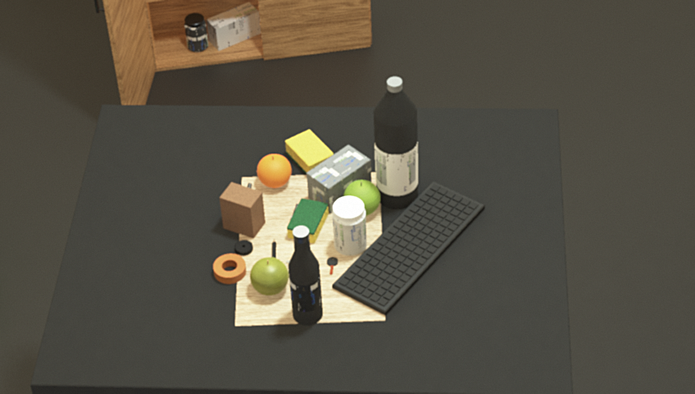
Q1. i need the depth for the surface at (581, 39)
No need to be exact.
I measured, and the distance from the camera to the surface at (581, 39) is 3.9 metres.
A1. 3.9 metres

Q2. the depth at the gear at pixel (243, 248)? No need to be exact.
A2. ~2.5 metres

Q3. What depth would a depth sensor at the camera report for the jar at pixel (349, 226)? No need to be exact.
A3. ~2.4 metres

